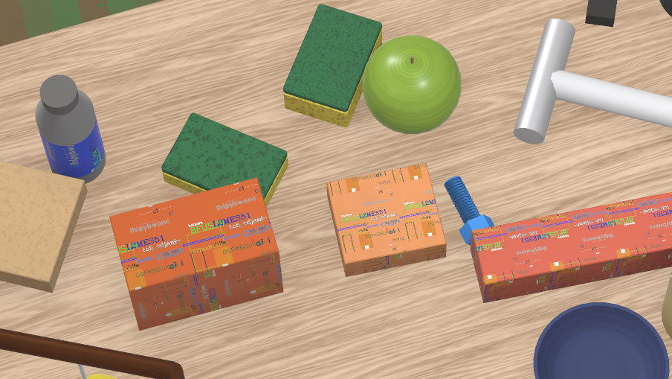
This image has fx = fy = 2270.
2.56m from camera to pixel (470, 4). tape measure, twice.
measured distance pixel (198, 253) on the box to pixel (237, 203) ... 0.07m
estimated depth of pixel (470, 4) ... 2.56m
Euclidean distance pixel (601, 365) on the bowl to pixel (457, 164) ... 0.28m
